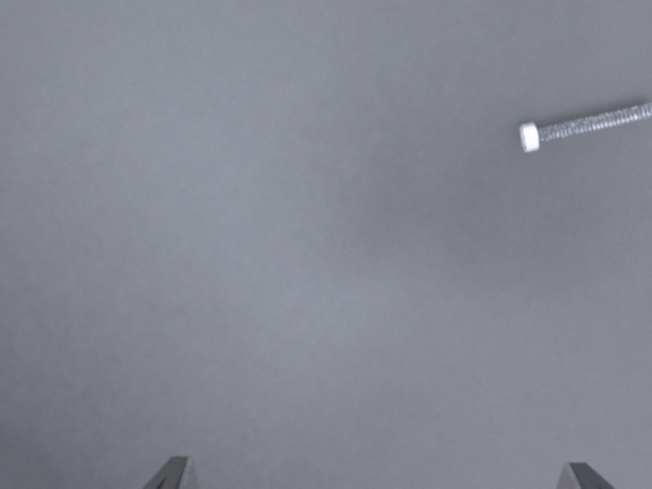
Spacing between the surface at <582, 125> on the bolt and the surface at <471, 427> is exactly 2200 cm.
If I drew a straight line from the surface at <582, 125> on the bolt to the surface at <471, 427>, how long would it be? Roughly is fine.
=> About 12 cm, going by the photo. Is 2200 cm a typo?
